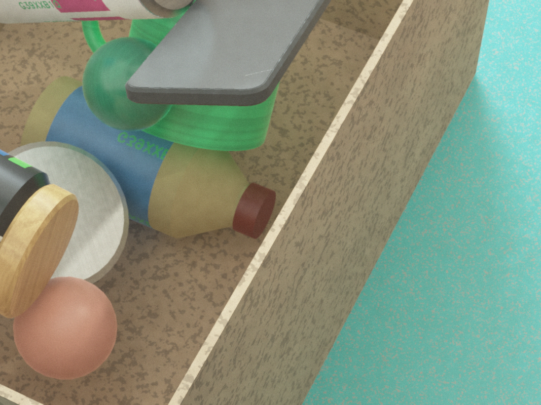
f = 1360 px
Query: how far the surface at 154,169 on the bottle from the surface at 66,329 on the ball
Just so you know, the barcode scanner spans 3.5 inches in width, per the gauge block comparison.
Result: 4.8 inches
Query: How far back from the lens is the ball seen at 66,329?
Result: 26.9 inches
